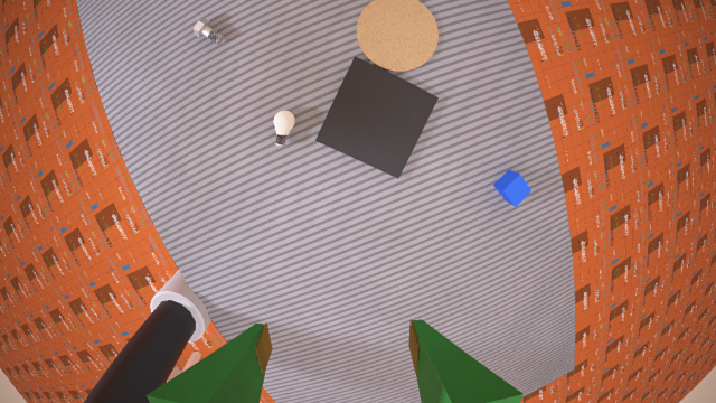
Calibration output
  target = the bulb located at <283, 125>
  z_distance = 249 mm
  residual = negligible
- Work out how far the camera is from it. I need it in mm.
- 249 mm.
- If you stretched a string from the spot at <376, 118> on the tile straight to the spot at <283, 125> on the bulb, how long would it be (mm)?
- 76 mm.
